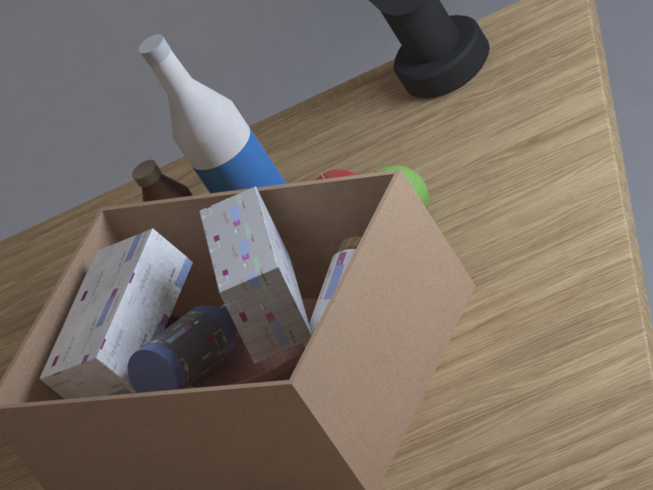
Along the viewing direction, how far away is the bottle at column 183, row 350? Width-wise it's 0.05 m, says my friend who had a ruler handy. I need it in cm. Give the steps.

Actual size = 5.0 cm (your figure)
Endpoints: (166, 329), (201, 375)
Size in pixels = √((201 - 166)² + (375 - 329)²) = 58 px
Focal length ≈ 3550 px
Depth = focal length × actual size / size in pixels = 3550 × 5.0 / 58 = 306.0 cm
